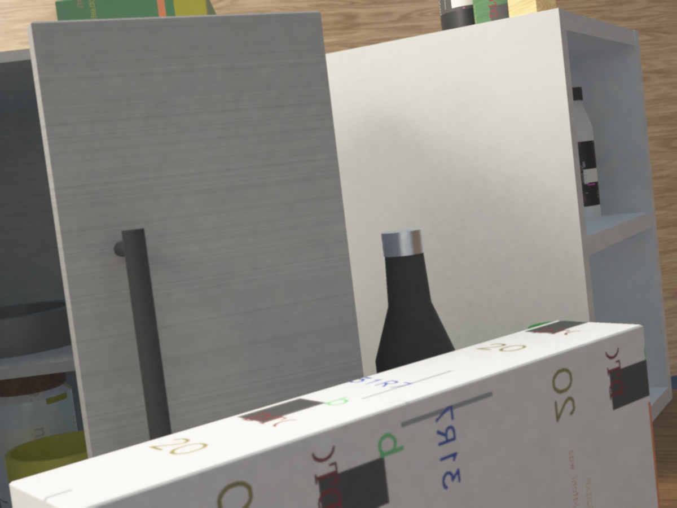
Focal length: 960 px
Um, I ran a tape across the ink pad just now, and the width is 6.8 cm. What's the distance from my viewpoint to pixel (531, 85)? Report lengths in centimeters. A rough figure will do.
That's 79 cm.
